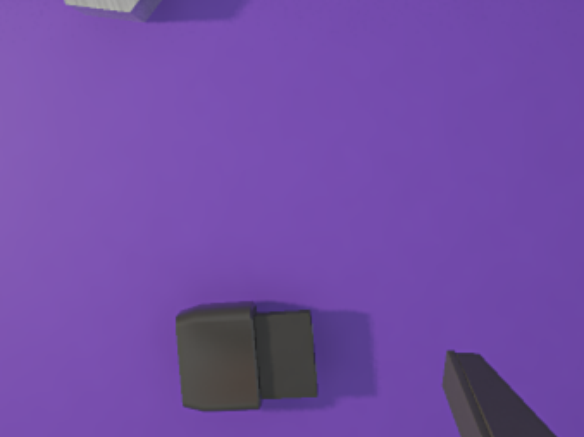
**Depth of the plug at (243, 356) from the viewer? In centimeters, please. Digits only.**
20.2

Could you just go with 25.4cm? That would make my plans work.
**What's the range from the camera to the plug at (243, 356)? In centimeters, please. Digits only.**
20.2

